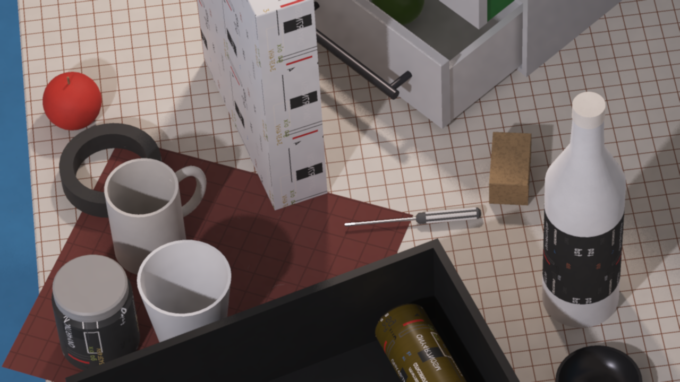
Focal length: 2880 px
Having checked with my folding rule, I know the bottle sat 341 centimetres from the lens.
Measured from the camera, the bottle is 341 centimetres away.
